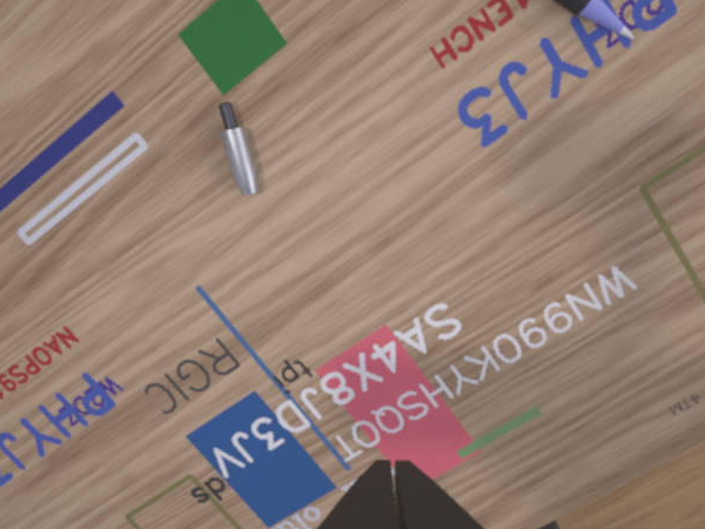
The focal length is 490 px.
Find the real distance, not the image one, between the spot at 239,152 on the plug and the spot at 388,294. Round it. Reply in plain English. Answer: A straight line from the spot at 239,152 on the plug to the spot at 388,294 would be 9cm long.
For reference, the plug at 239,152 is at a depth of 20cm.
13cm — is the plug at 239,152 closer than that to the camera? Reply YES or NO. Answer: NO
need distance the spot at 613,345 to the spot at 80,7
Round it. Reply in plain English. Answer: From the spot at 613,345 to the spot at 80,7 it is 27cm.
